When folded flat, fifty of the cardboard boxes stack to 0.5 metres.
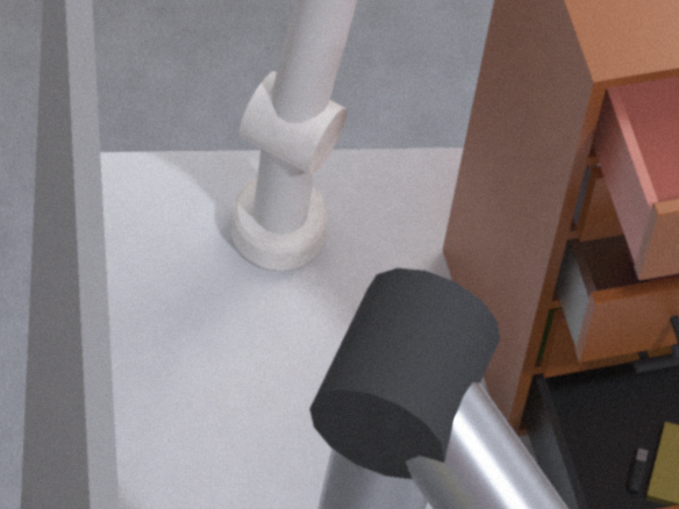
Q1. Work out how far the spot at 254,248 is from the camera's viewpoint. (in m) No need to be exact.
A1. 3.4 metres

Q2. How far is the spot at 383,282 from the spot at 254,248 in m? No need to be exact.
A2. 0.7 metres

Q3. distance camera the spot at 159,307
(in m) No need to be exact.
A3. 3.4 metres

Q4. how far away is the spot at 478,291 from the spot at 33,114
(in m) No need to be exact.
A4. 1.1 metres

